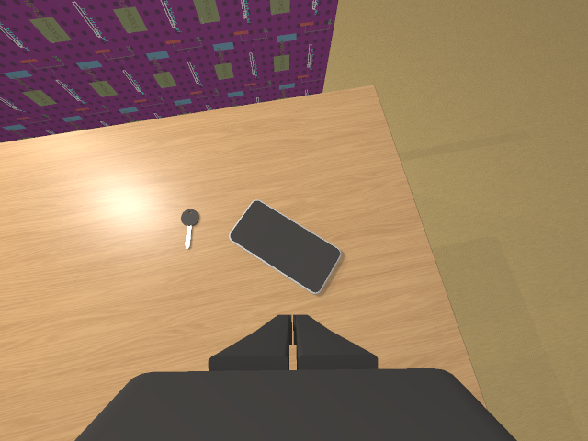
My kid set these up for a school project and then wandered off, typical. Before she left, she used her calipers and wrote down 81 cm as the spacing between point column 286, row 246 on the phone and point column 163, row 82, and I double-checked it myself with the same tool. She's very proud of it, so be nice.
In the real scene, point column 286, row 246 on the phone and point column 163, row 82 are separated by 81 cm, point to point.
